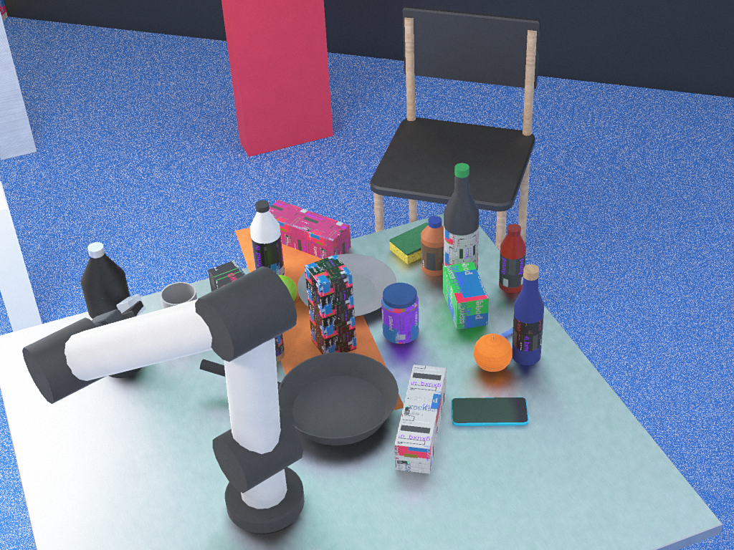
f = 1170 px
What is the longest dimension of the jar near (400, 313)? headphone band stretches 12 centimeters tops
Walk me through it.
Depth ≈ 245.8 cm
Edge pixels: (399, 283), (401, 343)
Apparent span = √((401 - 399)² + (343 - 283)²) = 60 px
True span = depth · apparent span / focal length = 245.8 · 60 / 1170 = 12.6 cm
